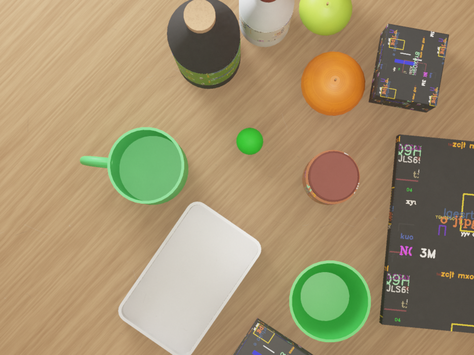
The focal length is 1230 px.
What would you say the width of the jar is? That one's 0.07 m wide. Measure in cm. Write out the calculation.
Actual span = 7.0 cm, as given
So the width is 7.0 cm.
